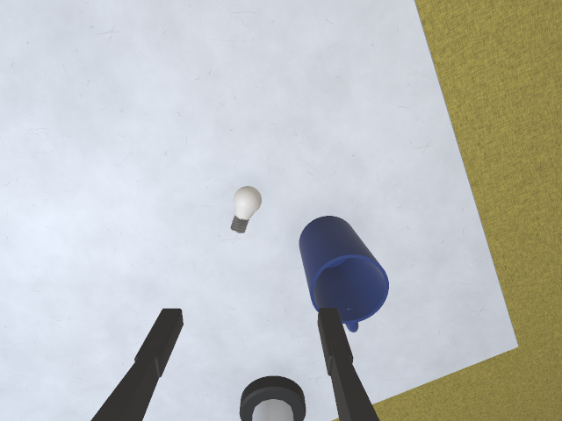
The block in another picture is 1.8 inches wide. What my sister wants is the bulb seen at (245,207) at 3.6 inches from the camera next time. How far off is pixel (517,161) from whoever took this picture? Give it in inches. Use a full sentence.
The scene depth at pixel (517,161) is 46.1 inches.

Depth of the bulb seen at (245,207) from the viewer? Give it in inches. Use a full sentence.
The range from the camera to the bulb seen at (245,207) is 11.6 inches.

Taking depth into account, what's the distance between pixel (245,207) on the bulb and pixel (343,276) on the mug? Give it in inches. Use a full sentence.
The segment joining pixel (245,207) on the bulb and pixel (343,276) on the mug has a length of 5.2 inches.

